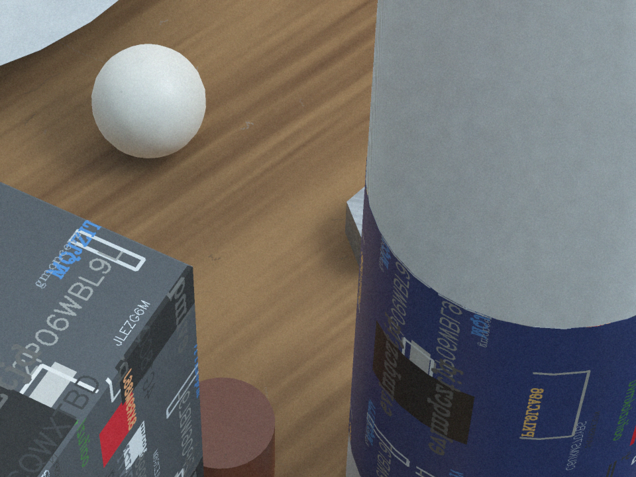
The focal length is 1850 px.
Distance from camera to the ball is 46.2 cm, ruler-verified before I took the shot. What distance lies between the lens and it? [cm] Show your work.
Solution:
Distance from the camera = 46.2 cm (from the question)
No estimate is needed, so the answer is 46.2 cm.
